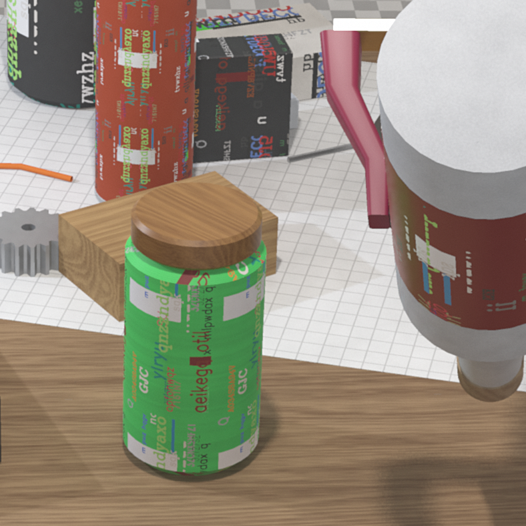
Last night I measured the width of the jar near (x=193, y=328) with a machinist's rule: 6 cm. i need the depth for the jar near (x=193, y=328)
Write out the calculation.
Physical size = 6.0 cm (from the question)
Opposite edges: (124, 328), (262, 330)
Size in the image = √((262 - 124)² + (330 - 328)²) = 138 px
Focal length ≈ 2630 px
Depth = focal length × physical size / size in the image = 2630 × 6.0 / 138 = 114.3 cm
